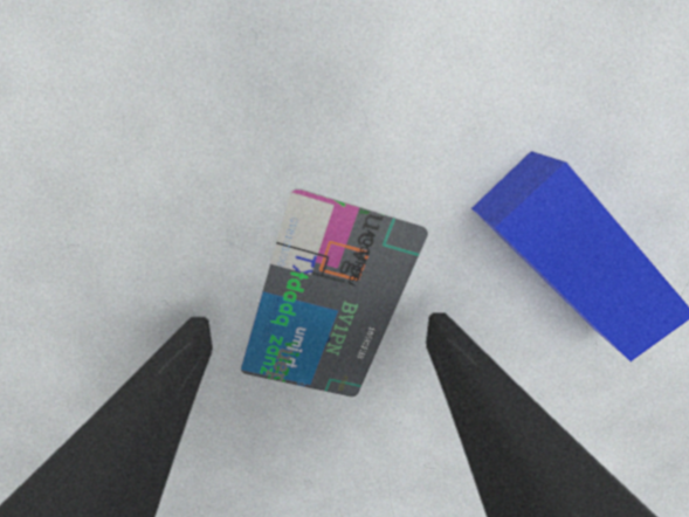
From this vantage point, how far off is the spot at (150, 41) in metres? 0.116 metres.
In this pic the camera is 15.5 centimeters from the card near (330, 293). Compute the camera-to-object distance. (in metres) 0.155 metres.
